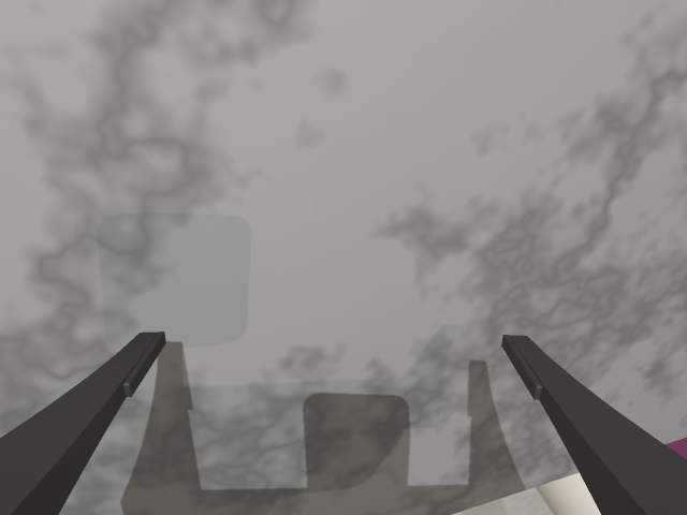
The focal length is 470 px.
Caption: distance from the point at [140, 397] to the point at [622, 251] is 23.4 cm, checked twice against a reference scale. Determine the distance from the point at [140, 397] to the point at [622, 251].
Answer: 23.4 cm
